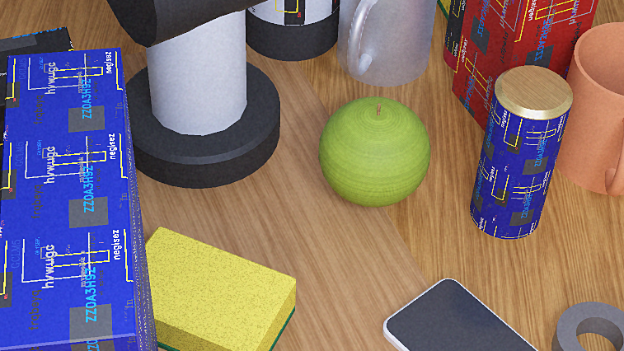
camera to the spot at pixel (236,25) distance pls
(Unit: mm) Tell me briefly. Roughly 784 mm from the viewpoint.
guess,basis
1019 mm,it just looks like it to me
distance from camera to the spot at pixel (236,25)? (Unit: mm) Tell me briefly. I'd estimate 784 mm.
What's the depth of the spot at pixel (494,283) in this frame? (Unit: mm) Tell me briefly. It's 797 mm away.
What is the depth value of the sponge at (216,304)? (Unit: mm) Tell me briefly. Looks like 732 mm.
